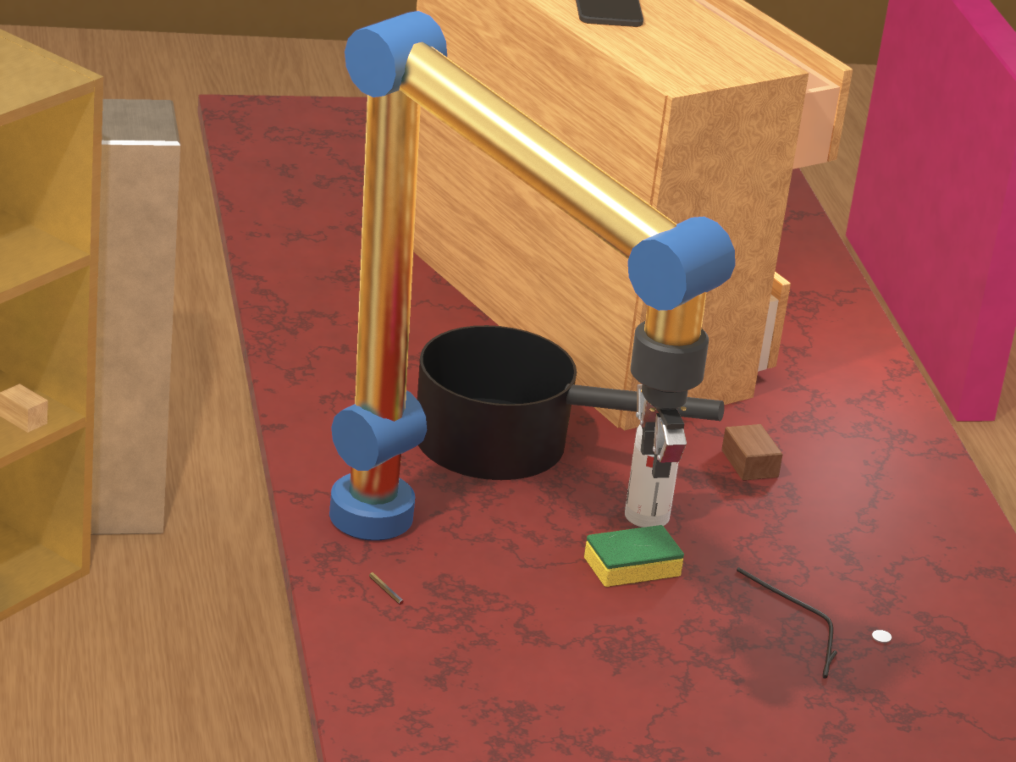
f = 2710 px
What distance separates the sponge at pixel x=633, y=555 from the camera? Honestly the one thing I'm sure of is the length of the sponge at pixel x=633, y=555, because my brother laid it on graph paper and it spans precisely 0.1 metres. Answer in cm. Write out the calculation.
Physical span = 10.0 cm (from the question)
Edge pixels: (587, 562), (680, 549)
Span in pixels = sqrt((680 - 587)**2 + (562 - 549)**2) = 94 px
Distance = focal length * physical span / span in pixels = 2710 * 10.0 / 94 = 288.3 cm
